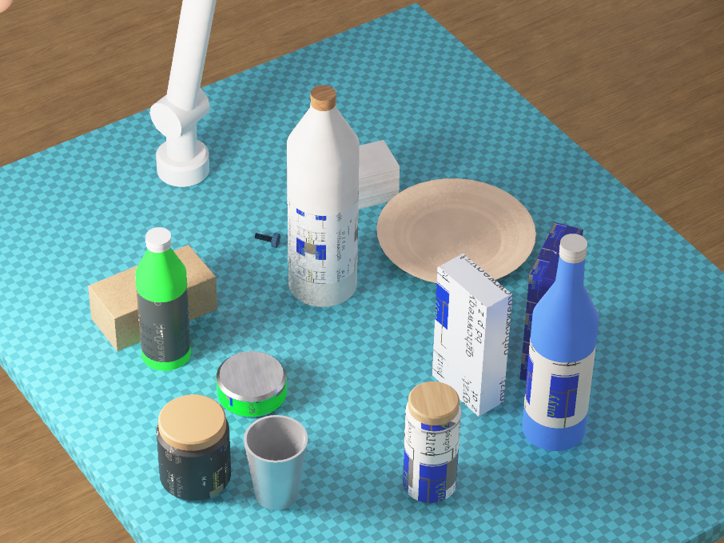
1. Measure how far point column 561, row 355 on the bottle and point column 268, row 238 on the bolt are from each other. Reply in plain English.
Straight-line distance, point column 561, row 355 on the bottle to point column 268, row 238 on the bolt: 52 cm.
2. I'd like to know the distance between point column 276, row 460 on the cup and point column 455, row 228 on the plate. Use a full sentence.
The distance from point column 276, row 460 on the cup to point column 455, row 228 on the plate is 49 cm.
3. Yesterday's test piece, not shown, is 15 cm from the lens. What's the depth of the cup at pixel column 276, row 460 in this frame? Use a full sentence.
The scene depth at the cup at pixel column 276, row 460 is 256 cm.
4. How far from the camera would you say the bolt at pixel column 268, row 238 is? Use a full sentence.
The distance between the lens and the bolt at pixel column 268, row 238 is 286 cm.
